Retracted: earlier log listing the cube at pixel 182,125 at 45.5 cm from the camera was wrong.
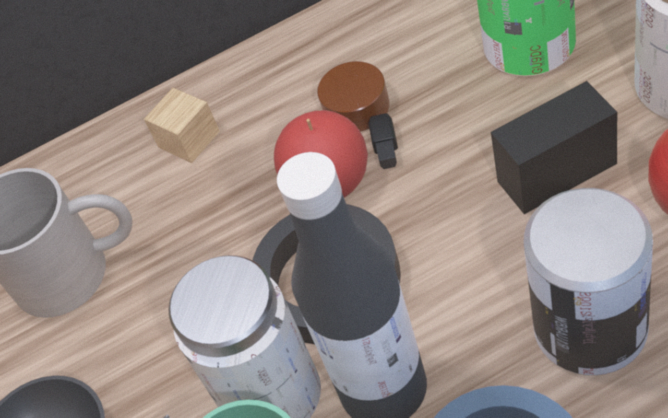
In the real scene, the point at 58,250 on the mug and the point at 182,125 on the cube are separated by 14.8 cm, point to point.
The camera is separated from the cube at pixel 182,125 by 85.9 cm.
